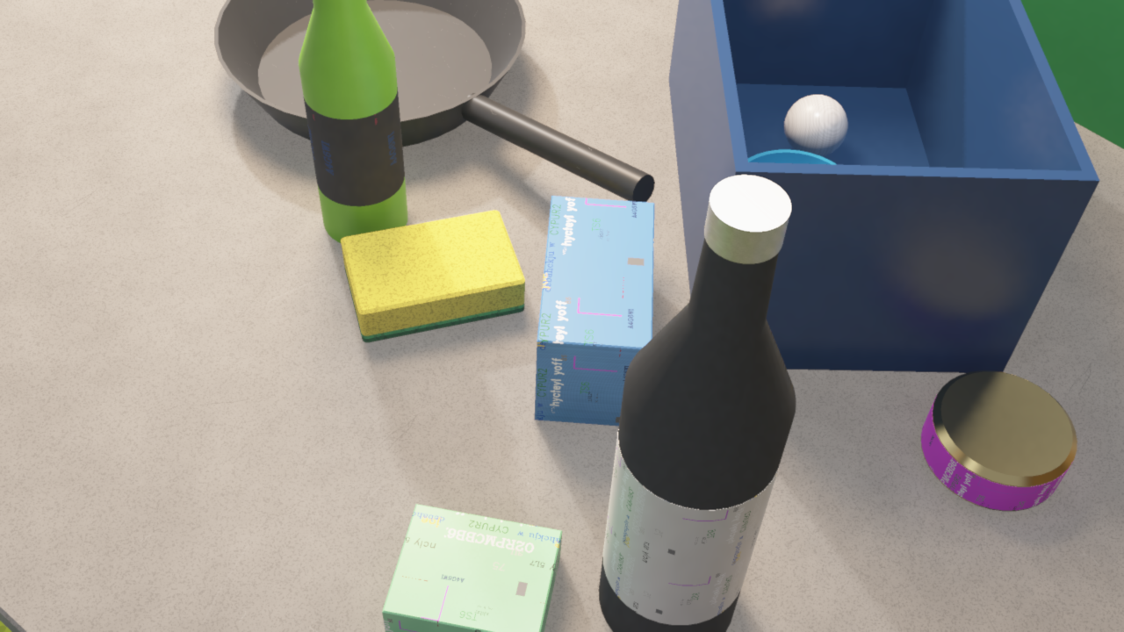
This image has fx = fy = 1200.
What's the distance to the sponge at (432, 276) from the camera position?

78 centimeters

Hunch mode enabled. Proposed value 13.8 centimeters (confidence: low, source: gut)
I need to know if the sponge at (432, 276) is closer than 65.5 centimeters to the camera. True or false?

False

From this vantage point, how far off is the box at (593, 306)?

70.5 centimeters

